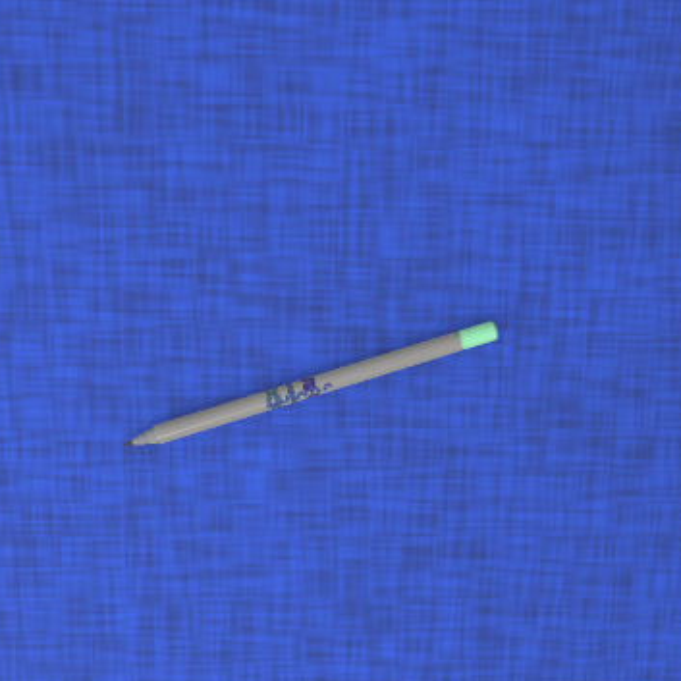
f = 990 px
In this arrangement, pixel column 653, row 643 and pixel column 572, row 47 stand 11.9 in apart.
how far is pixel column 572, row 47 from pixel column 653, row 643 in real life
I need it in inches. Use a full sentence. A string stretched from pixel column 653, row 643 to pixel column 572, row 47 would measure 11.9 in.
